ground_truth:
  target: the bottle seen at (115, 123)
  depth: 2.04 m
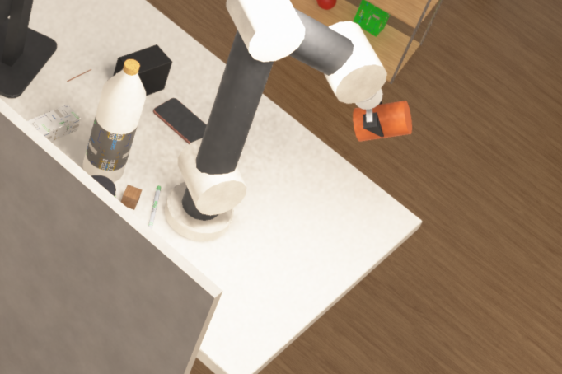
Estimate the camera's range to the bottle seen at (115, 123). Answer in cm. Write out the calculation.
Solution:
Depth = 204.0 cm (given)
Answer: 204.0 cm
